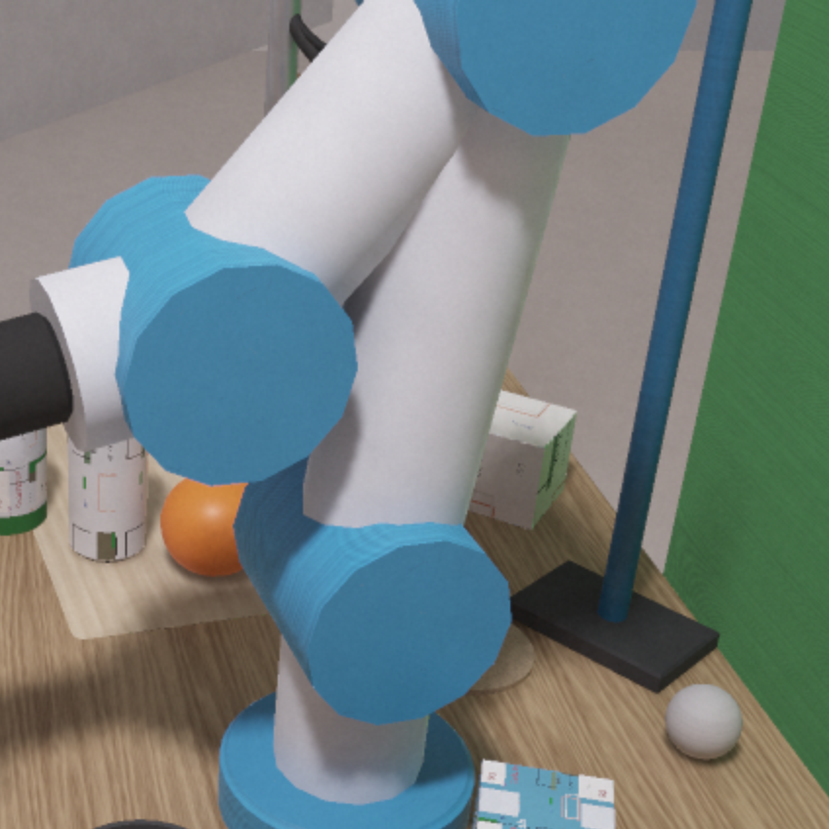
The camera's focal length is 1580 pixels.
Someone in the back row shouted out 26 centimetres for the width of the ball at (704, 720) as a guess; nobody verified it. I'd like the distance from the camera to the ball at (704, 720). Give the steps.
Physical size ≈ 4.2 cm
Edges: (665, 721), (741, 721)
Size in pixels = 741 − 665 = 76 px
Depth = focal length × physical size ÷ size in pixels = 1580 × 4.2 ÷ 76 = 87.3 cm
